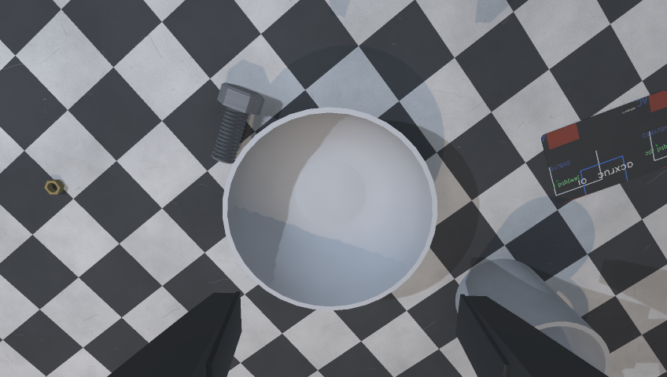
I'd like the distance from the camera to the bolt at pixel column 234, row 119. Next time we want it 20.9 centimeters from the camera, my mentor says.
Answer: It's roughly 25.6 centimeters from the lens.
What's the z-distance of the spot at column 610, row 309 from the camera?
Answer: Looks like 31.6 centimeters.
